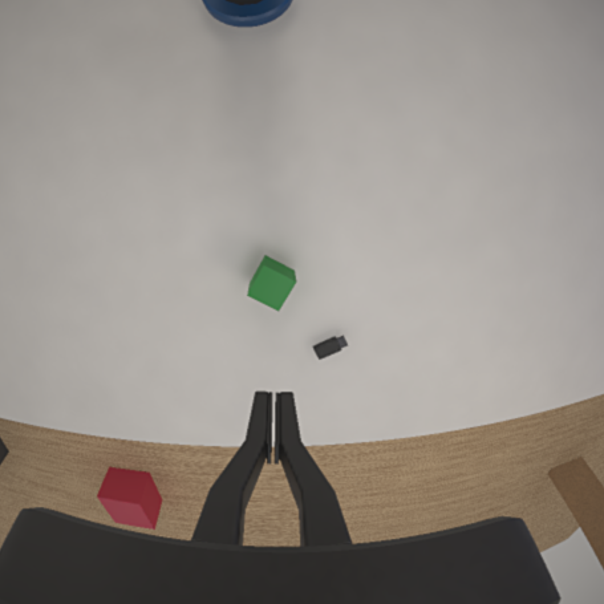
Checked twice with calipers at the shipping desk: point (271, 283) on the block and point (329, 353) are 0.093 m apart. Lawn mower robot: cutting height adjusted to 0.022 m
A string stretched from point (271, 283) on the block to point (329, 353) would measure 0.093 m.
